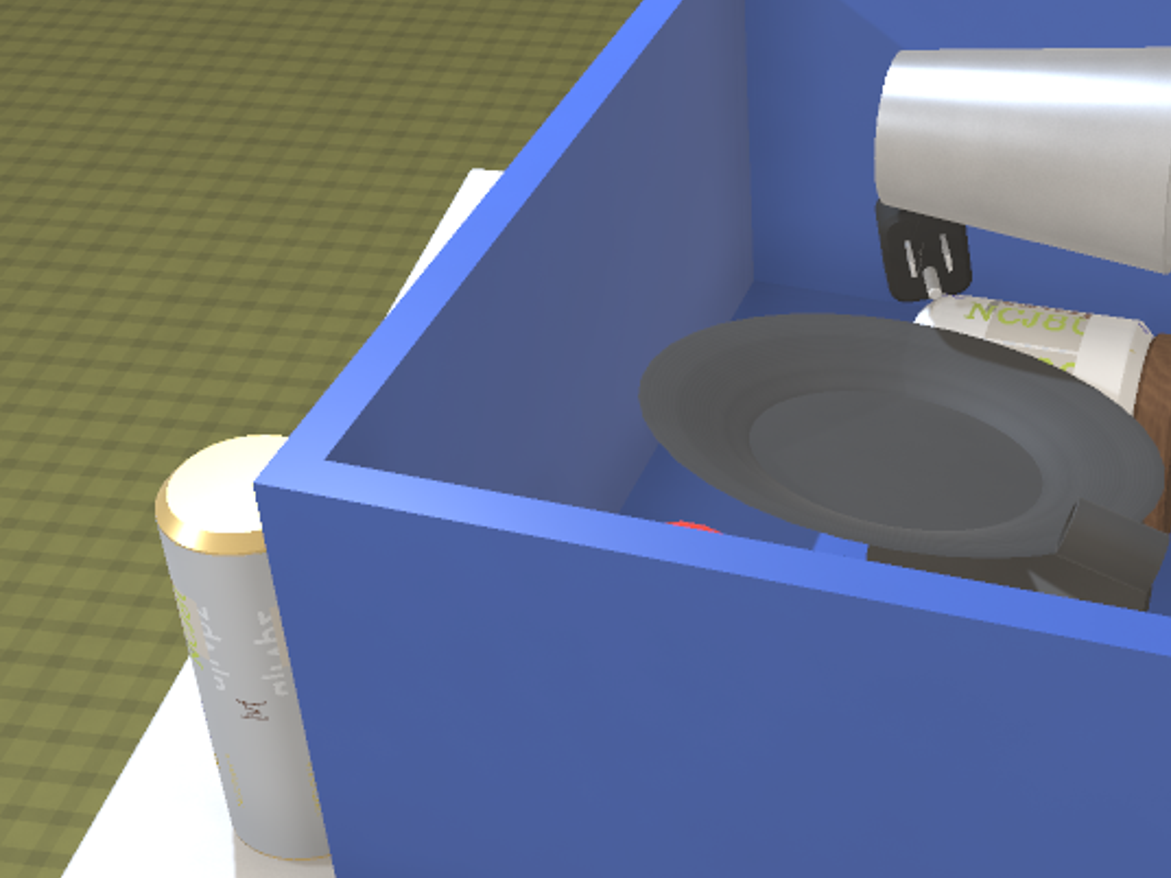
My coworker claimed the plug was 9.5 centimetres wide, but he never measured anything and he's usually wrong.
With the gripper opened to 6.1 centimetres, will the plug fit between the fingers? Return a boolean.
true
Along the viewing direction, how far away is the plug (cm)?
76.6
